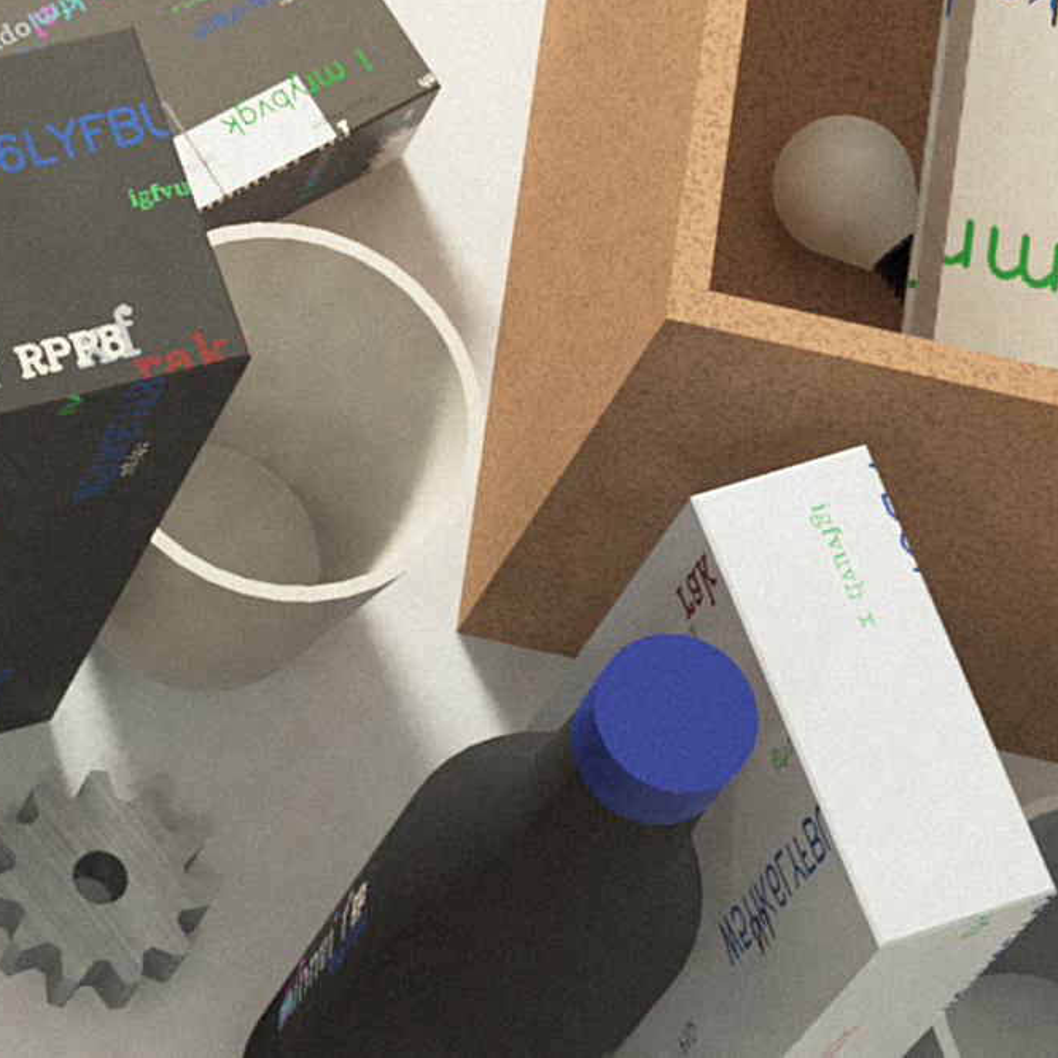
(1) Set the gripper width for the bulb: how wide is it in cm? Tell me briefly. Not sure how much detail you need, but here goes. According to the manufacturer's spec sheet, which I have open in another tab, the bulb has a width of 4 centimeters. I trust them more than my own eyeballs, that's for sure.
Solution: According to the information above, 4 centimeters.
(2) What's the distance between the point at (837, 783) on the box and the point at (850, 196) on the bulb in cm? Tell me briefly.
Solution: It comes to 29 centimeters.
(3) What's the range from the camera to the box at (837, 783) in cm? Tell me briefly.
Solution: It's 183 centimeters away.
